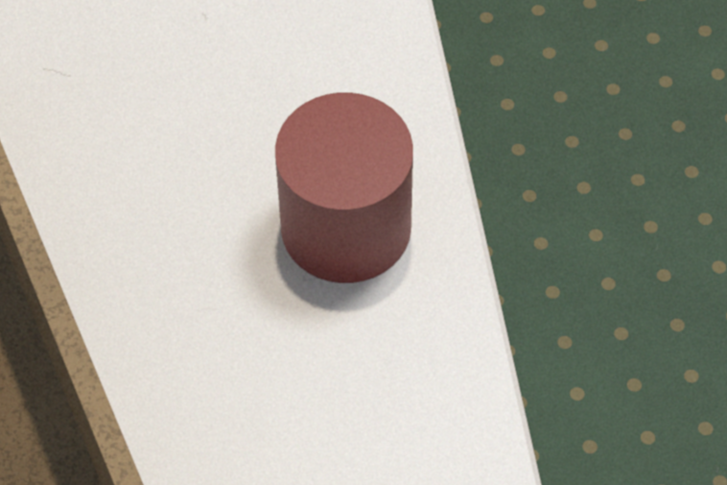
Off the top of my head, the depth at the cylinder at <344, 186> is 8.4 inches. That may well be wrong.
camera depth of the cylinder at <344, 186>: 27 inches.
